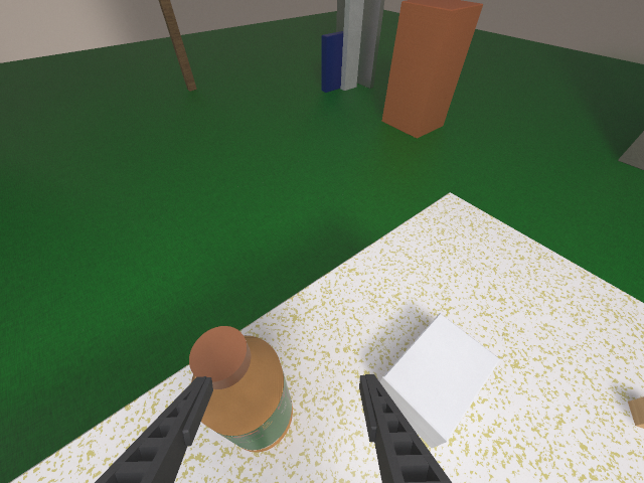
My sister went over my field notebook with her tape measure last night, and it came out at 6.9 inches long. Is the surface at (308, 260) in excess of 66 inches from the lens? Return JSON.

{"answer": false}

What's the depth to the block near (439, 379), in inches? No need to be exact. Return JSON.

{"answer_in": 10}

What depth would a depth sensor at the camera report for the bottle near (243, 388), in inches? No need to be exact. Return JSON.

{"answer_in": 6}

